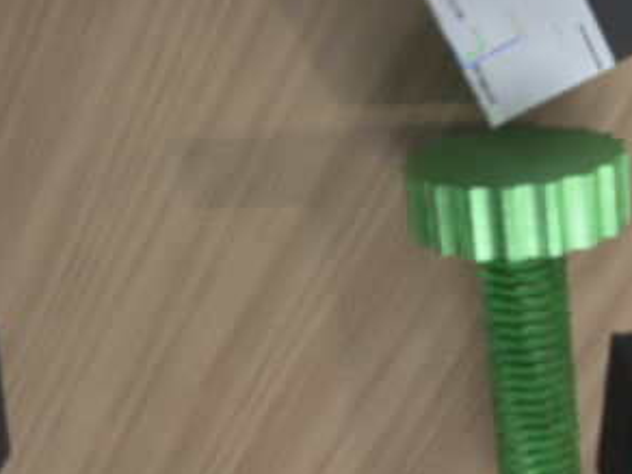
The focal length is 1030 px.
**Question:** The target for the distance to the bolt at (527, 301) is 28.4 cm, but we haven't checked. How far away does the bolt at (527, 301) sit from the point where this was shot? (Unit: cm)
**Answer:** 22 cm.

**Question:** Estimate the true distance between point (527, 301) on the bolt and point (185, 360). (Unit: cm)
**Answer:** 9.5 cm.

